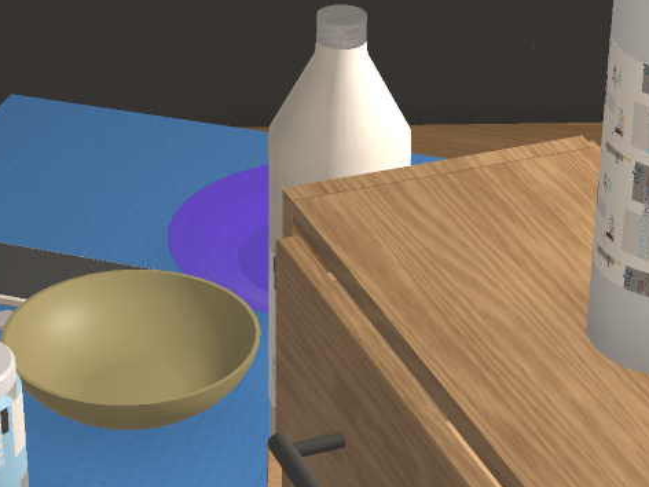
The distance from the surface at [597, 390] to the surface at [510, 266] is 114 mm.
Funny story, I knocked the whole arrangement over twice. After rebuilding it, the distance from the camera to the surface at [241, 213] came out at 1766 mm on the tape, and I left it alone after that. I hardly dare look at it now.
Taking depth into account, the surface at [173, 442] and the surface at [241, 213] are 300 mm apart.
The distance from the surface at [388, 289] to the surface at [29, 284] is 643 mm.
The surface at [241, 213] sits 1766 mm from the camera.
